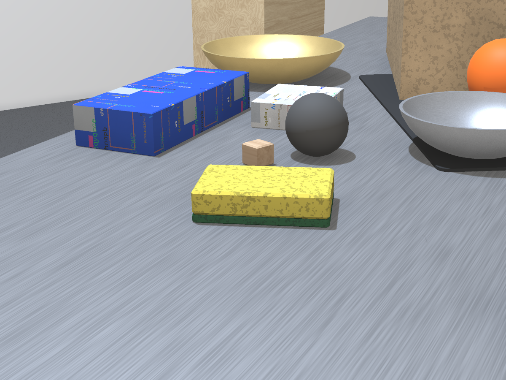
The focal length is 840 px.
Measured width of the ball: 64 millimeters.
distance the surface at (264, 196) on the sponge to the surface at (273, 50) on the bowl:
676 millimeters
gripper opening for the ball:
64 millimeters
